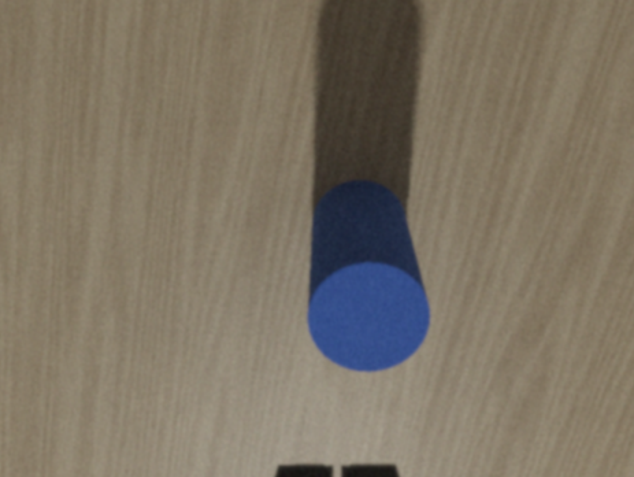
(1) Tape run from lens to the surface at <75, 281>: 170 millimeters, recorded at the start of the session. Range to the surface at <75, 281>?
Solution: 170 millimeters
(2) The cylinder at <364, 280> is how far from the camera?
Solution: 124 millimeters
